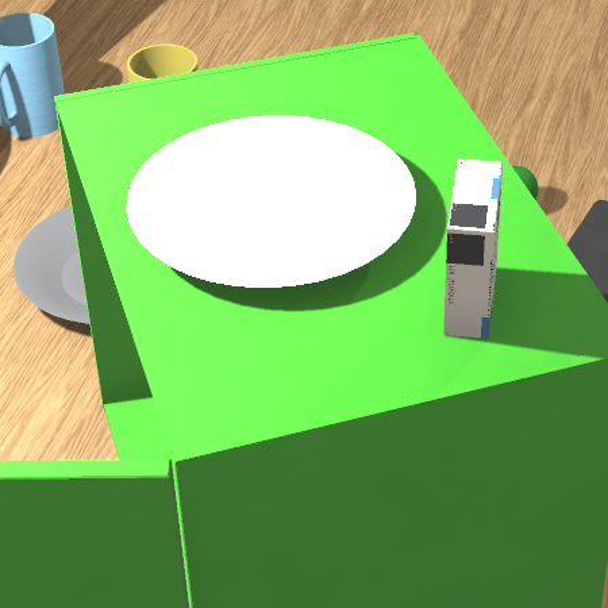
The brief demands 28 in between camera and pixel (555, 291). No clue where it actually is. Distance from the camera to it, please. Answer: 38.3 in
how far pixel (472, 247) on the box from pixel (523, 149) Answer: 30.4 in
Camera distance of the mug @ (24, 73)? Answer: 64.4 in
